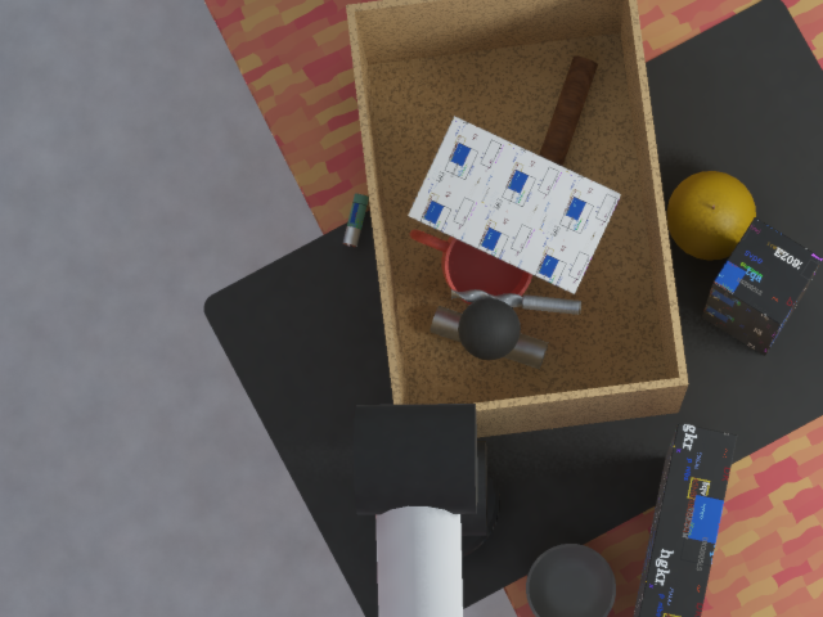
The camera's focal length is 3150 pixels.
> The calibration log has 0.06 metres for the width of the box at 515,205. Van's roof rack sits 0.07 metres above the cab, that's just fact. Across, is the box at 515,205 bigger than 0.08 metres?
no
